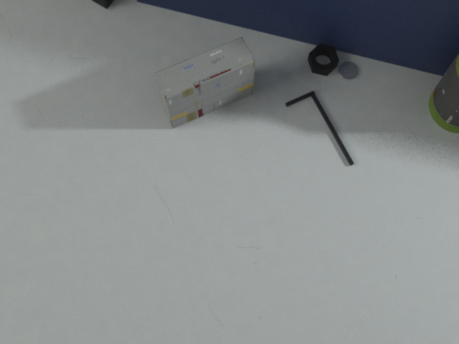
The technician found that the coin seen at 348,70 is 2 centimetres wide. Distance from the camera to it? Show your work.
Real size = 2.0 cm, as given
Edge pixels: (338, 70), (358, 70)
Size in pixels = 358 - 338 = 20 px
Focal length: about 670 px
Distance from the camera = focal length * real size / size in pixels = 670 * 2.0 / 20 = 67.0 cm
